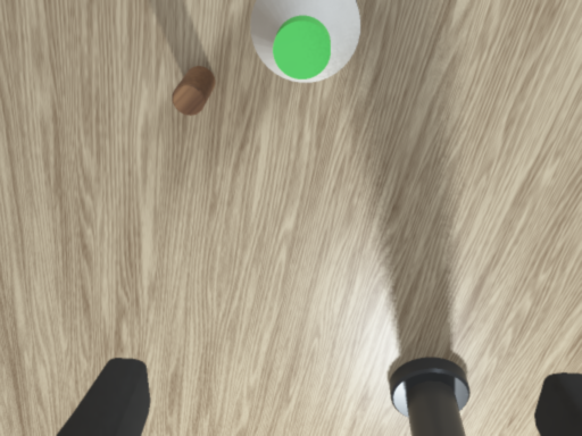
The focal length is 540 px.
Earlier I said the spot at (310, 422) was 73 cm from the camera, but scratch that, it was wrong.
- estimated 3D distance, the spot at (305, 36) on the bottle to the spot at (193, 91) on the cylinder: 15.8 cm.
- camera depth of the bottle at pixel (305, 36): 27.4 cm.
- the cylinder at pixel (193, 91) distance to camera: 40.9 cm.
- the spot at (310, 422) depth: 68.5 cm.
